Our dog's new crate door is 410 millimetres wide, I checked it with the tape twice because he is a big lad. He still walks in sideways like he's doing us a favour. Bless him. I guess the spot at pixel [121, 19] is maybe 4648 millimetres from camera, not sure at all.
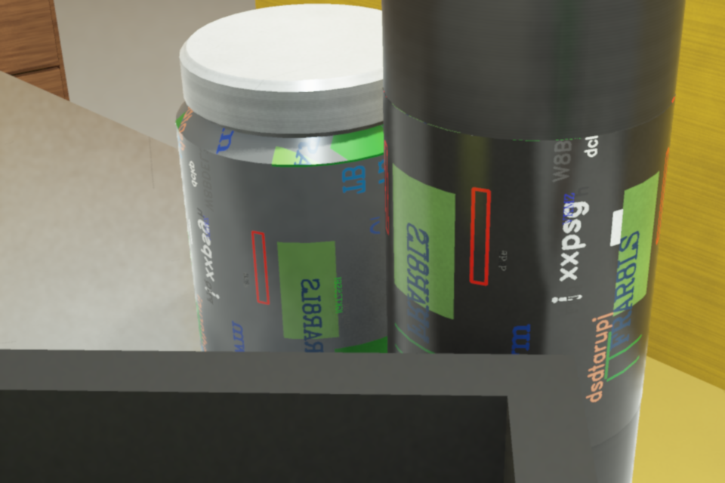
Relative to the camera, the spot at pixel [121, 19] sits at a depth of 3507 millimetres.
